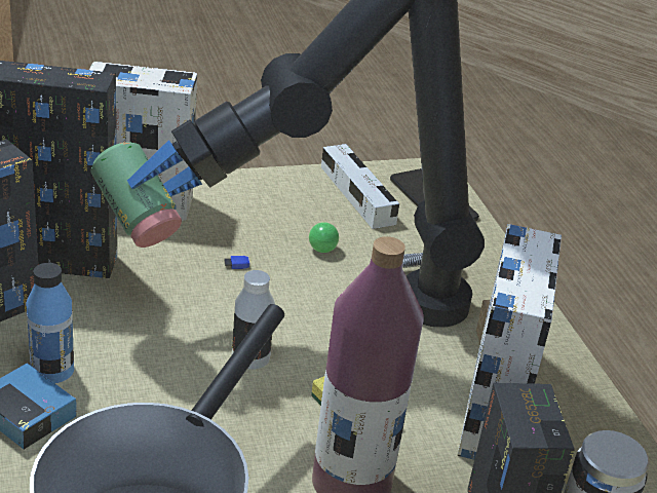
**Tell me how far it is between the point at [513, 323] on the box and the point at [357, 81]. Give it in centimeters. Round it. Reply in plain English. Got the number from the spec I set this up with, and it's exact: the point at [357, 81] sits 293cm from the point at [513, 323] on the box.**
The direct distance between the point at [513, 323] on the box and the point at [357, 81] works out to 293cm.

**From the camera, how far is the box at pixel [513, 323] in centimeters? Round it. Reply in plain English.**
Along the camera's viewing axis, the box at pixel [513, 323] is 114cm out.

